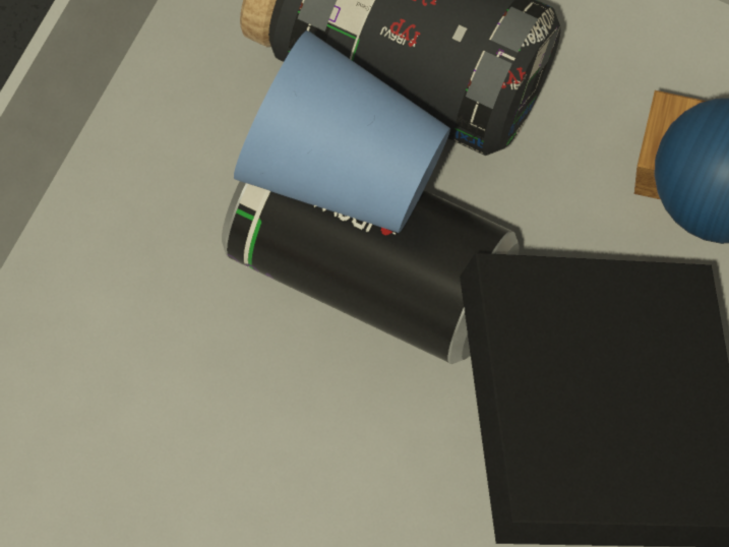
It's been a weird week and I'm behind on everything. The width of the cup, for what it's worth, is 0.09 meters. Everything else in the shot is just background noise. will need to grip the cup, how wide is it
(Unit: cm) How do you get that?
Actual size ≈ 9.0 cm (your figure)
Answer: 9.0 cm
